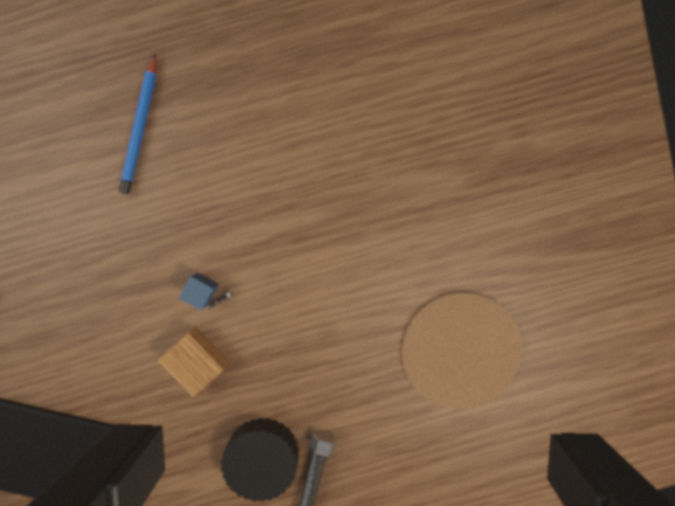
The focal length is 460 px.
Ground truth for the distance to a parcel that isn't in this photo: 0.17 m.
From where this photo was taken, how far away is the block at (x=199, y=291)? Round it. 0.35 m
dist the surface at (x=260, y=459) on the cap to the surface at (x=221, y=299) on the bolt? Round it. 0.13 m
